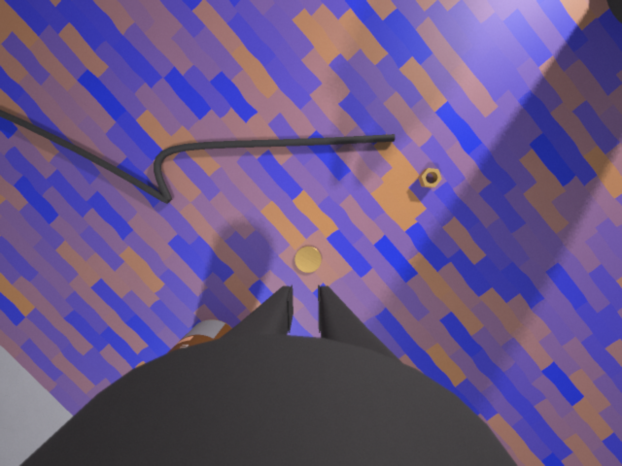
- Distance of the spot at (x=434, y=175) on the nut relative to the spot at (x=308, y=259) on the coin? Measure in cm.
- 14.1 centimeters.
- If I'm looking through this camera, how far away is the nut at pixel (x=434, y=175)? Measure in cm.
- 22.6 centimeters.
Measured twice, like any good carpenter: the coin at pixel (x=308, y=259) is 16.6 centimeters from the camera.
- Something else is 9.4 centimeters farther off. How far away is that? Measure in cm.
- 26 centimeters.
